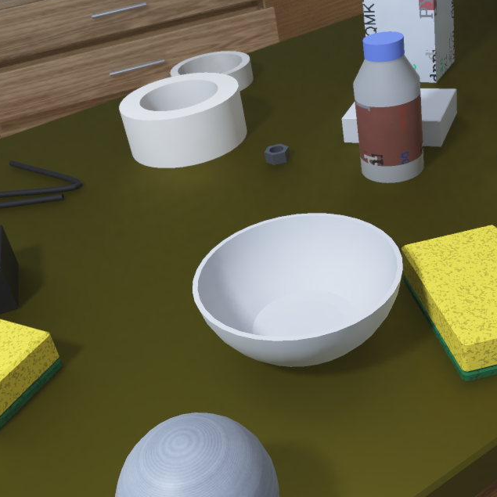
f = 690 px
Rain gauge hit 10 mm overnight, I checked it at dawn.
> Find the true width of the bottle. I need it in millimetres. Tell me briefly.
In reality, the bottle is 49 millimeters wide.
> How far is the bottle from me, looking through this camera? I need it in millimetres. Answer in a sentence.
The distance from the camera to the bottle is 513 millimeters.
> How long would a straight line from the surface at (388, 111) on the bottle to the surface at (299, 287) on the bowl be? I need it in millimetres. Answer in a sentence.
The distance from the surface at (388, 111) on the bottle to the surface at (299, 287) on the bowl is 161 millimeters.
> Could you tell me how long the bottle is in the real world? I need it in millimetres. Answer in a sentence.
The span of the bottle along its longest direction is 115 millimeters.
